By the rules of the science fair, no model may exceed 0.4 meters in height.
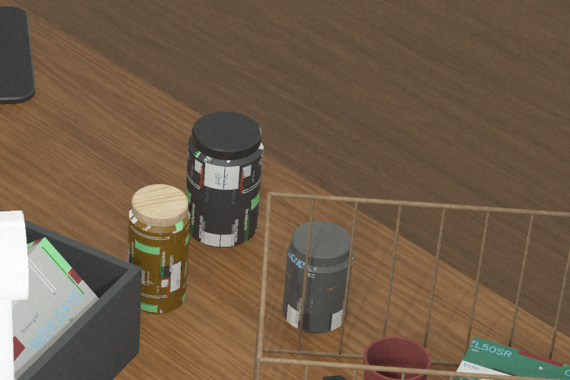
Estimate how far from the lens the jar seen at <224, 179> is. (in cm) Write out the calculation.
Physical size ≈ 15.9 cm
Endpoints: (219, 247), (228, 111)
Size in pixels = √((228 - 219)² + (247 - 111)²) = 136 px
Focal length ≈ 2170 px
Distance from the camera = focal length · physical size / size in pixels = 2170 · 15.9 / 136 = 253.7 cm
